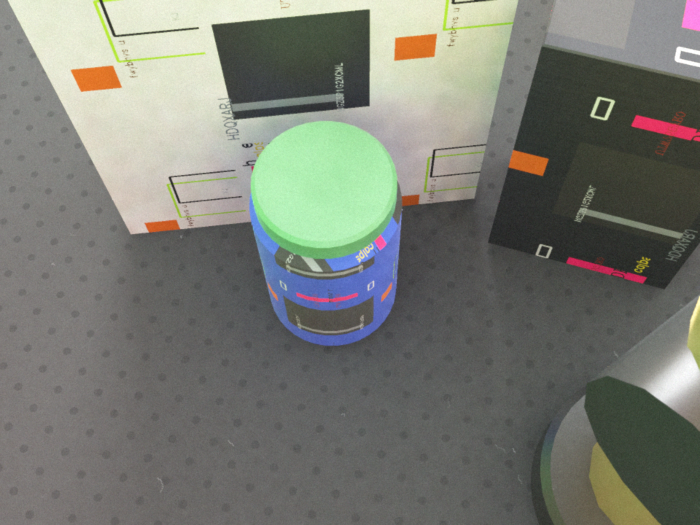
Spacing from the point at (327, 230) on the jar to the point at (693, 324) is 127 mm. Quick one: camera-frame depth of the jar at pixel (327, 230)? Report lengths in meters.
around 0.305 m

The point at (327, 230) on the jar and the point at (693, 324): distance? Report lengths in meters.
0.127 m

